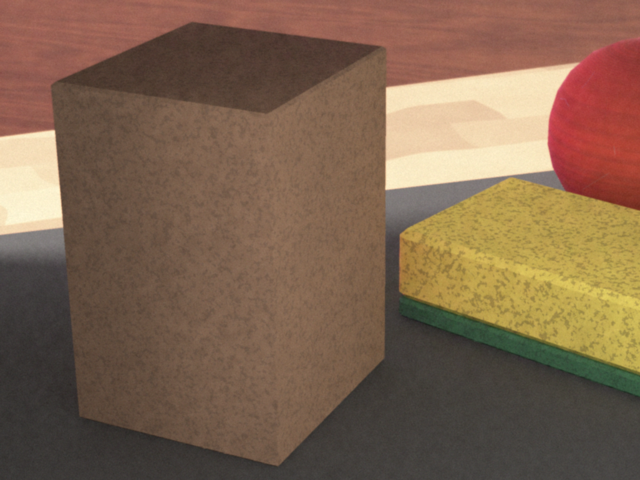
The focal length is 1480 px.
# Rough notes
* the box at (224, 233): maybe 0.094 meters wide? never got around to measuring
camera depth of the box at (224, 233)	0.337 meters
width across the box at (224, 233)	0.084 meters
